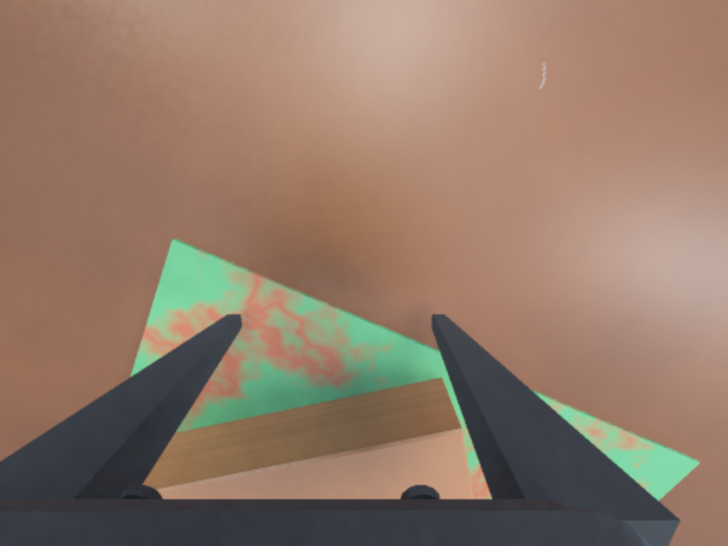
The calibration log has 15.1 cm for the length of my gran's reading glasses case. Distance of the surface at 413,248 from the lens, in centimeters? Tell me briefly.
The camera is separated from the surface at 413,248 by 13.3 cm.
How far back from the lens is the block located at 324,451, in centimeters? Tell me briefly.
Along the camera's viewing axis, the block located at 324,451 is 12.8 cm out.
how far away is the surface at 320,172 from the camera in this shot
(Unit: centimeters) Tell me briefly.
The surface at 320,172 is at a depth of 12.2 cm.
